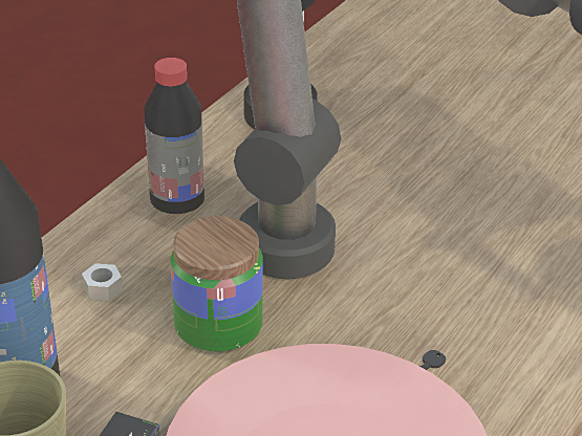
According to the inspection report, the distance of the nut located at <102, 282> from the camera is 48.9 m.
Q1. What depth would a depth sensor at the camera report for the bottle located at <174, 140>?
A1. About 51.2 in

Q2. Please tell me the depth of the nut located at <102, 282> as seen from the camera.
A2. It looks closer to 48.9 in, so I'd double-check that 48.9 m.

